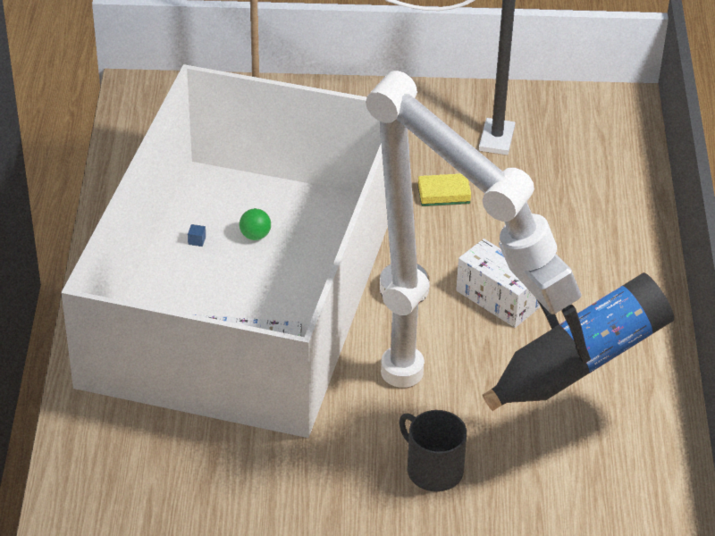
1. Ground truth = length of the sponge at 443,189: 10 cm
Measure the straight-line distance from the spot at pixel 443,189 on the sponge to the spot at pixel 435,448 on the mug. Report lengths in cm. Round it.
around 66 cm
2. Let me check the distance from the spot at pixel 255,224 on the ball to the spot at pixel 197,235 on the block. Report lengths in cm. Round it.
around 11 cm
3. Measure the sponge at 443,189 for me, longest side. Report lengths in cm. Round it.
10 cm
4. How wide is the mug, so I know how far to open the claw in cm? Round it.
around 10 cm
